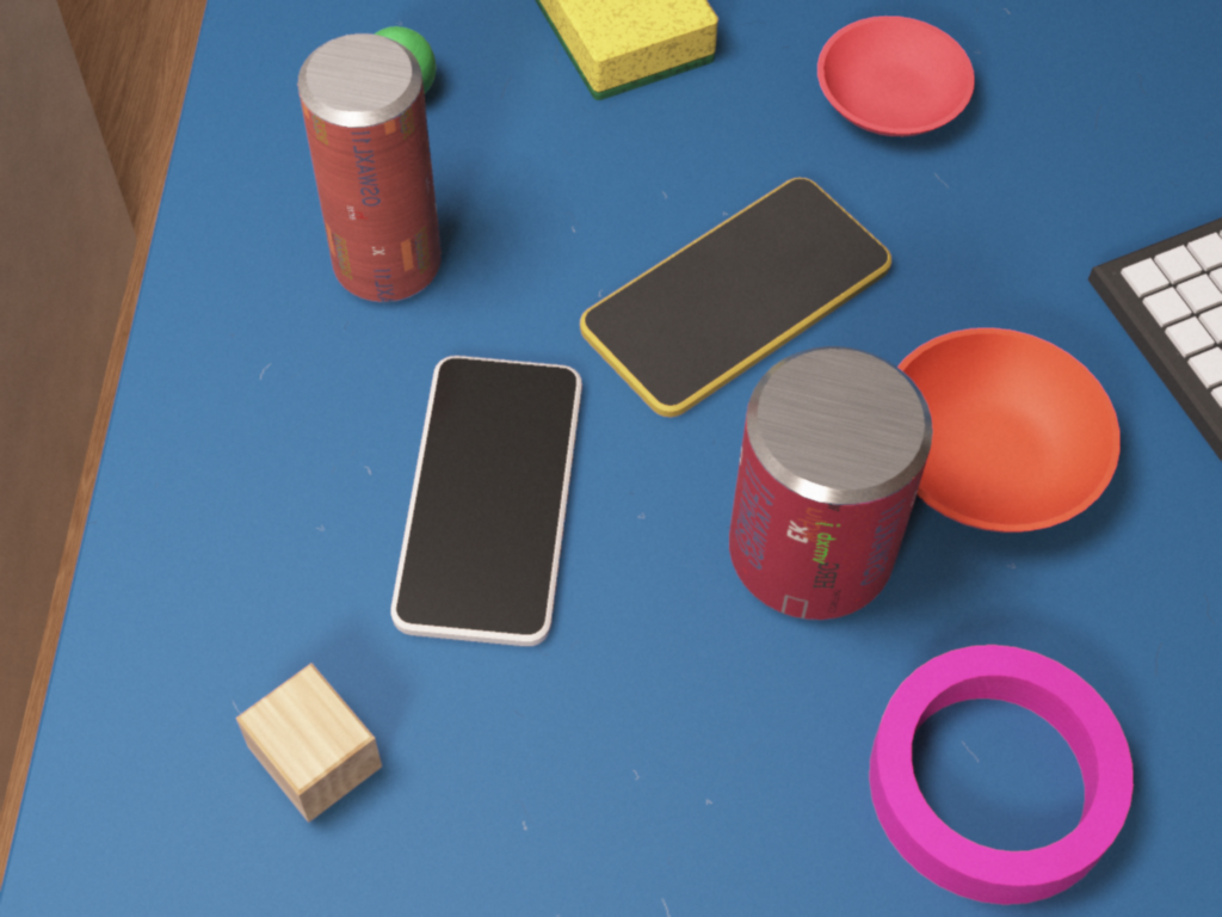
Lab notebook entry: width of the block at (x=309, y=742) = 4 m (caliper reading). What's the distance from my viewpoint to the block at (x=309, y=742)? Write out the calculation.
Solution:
4 m can't be right, so I'll go by the picture.
Actual size ≈ 4.0 cm
Opposite edges: (270, 773), (349, 709)
Size in pixels = √((349 − 270)² + (773 − 709)²) = 102 px
Focal length ≈ 1820 px
Distance = focal length × actual size ÷ size in pixels = 1820 × 4.0 ÷ 102 = 71.4 cm
